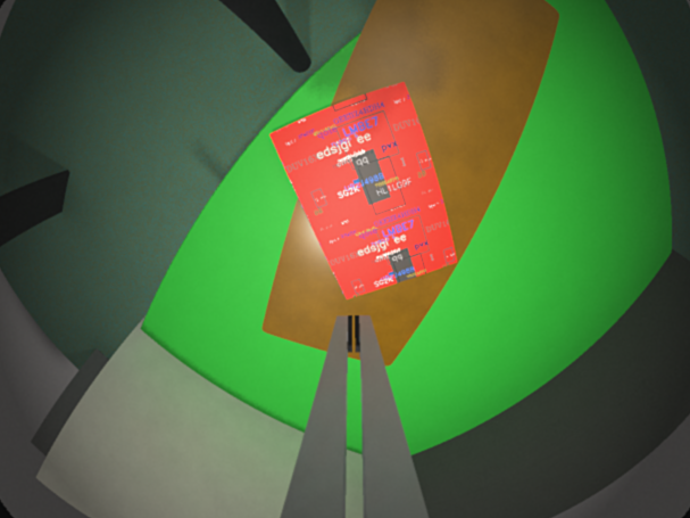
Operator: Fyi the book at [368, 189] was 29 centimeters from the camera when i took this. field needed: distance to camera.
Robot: 29 centimeters
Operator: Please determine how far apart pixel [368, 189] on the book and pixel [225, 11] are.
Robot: 119.7 centimeters
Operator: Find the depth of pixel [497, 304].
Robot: 37.7 centimeters
